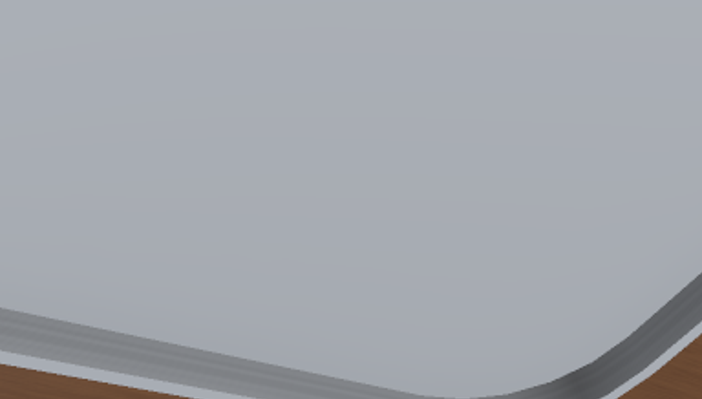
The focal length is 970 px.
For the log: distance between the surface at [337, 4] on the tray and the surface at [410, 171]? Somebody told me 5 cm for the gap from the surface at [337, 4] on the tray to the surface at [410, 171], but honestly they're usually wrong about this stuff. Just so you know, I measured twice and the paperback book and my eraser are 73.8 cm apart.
~4.3 cm

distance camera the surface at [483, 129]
~18.4 cm

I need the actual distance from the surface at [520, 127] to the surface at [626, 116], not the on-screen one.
~2.2 cm

